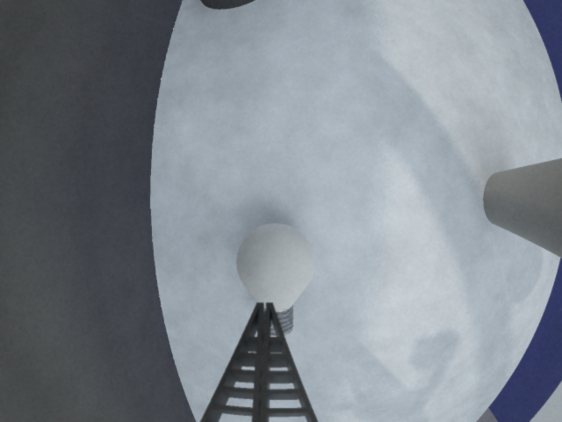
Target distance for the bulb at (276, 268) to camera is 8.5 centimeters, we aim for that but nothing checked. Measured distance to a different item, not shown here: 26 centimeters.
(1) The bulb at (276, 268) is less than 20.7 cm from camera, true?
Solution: yes
